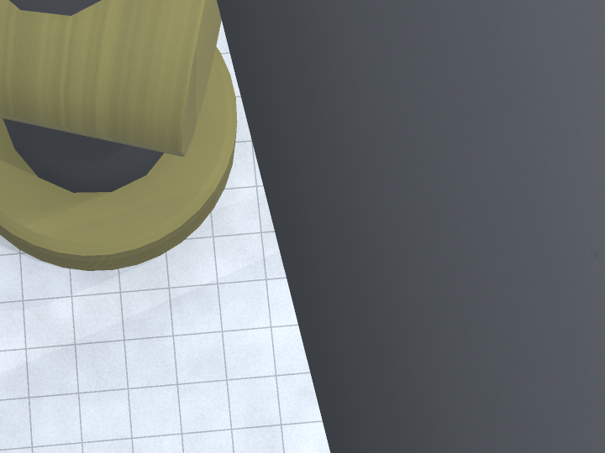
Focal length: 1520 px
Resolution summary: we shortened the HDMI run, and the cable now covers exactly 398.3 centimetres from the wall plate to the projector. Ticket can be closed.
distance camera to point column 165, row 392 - 61 centimetres
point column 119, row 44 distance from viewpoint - 44.5 centimetres
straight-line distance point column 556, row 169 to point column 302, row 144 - 3.2 centimetres
